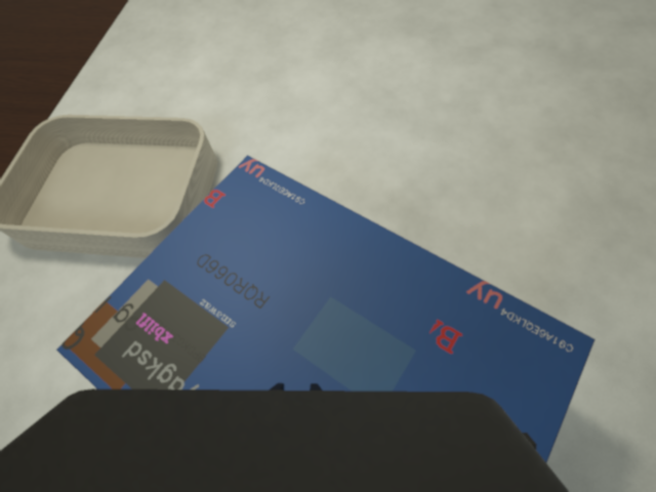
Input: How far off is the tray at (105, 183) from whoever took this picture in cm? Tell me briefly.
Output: The camera is 38.9 cm from the tray at (105, 183).
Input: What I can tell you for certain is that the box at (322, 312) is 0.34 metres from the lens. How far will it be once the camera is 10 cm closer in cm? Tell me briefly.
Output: Going by the figure you gave, it's 24 cm.
